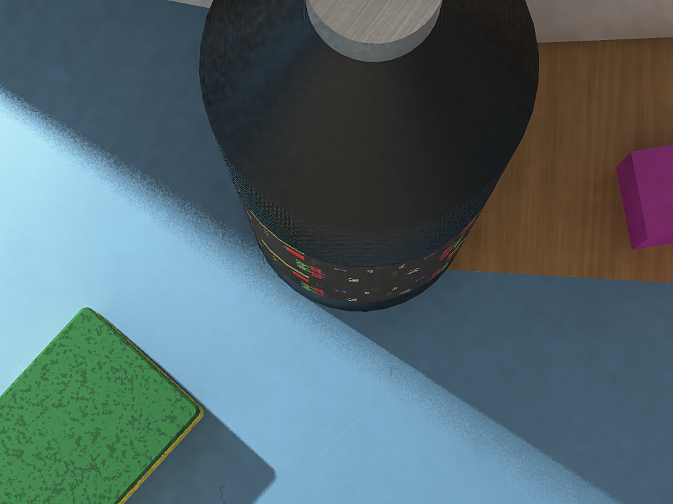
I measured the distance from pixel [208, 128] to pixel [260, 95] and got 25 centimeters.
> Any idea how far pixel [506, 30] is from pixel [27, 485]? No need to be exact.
About 28 centimeters
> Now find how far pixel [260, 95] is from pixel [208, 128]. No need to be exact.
25 centimeters
